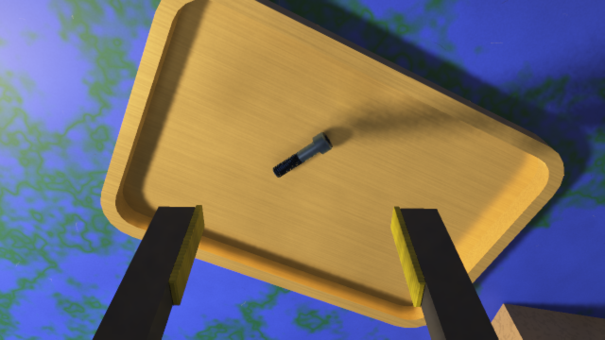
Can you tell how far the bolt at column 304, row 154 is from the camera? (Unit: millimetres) 198
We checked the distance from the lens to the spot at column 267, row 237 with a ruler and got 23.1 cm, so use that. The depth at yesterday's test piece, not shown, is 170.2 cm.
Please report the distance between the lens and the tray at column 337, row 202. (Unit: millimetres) 220
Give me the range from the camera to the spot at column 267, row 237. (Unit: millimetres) 231
